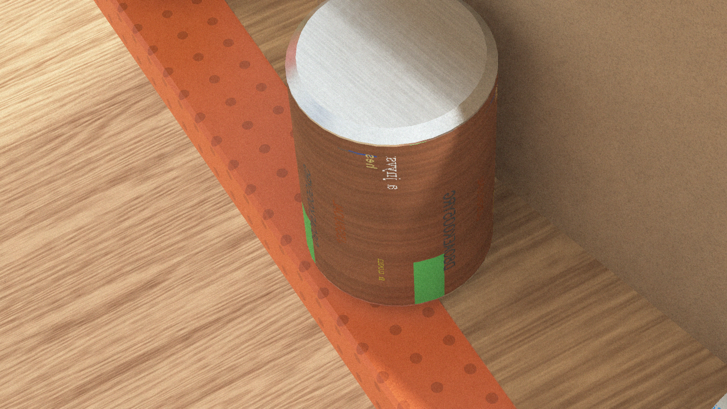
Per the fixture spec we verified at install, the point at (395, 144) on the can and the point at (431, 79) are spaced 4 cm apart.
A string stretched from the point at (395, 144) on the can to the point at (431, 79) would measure 4 cm.
